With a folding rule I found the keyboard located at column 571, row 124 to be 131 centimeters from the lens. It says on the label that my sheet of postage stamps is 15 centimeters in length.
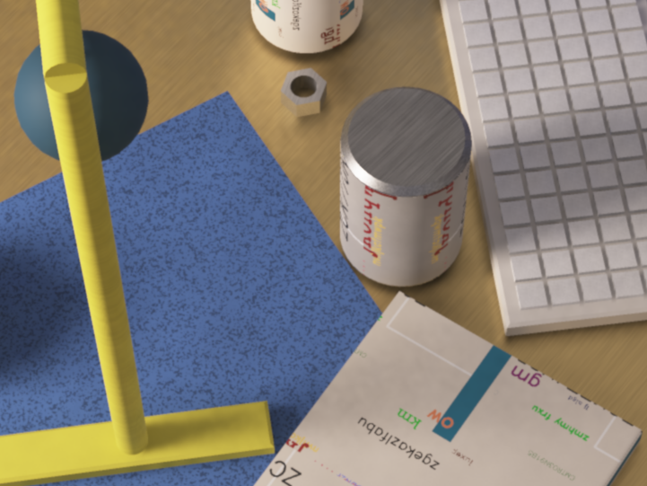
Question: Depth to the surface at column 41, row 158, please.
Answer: approx. 132 centimeters

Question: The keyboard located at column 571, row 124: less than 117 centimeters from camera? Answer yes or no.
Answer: no

